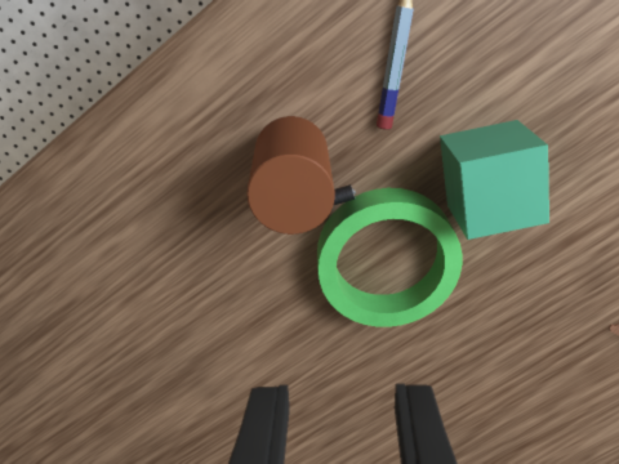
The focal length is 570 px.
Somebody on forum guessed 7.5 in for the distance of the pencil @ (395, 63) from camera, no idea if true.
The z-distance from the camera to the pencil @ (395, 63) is 13.3 in.
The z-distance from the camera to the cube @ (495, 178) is 12.9 in.
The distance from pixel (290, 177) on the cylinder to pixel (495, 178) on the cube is 4.8 in.
